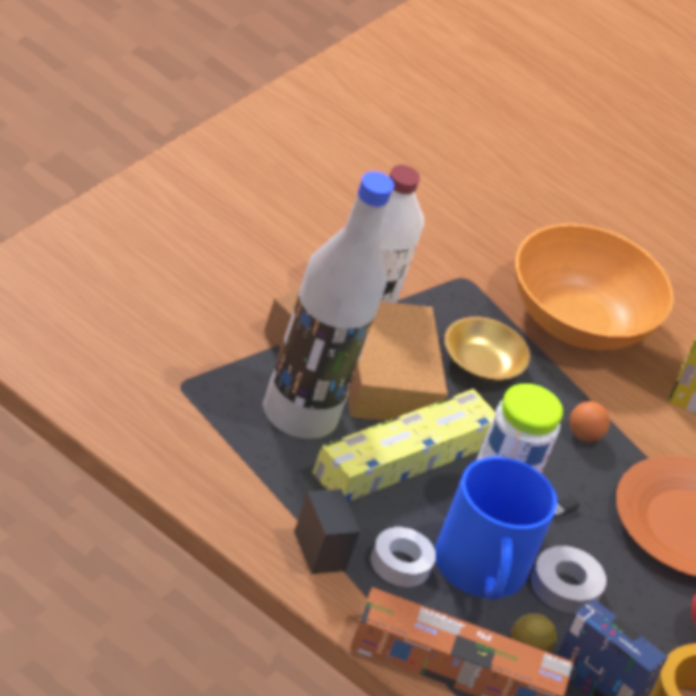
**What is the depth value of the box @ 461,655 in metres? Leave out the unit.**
2.91

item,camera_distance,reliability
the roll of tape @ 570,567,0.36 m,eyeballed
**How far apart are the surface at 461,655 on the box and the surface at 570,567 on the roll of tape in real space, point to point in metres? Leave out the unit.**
0.21

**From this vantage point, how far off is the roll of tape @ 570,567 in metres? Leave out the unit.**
3.06

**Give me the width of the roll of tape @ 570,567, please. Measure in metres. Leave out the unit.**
0.07

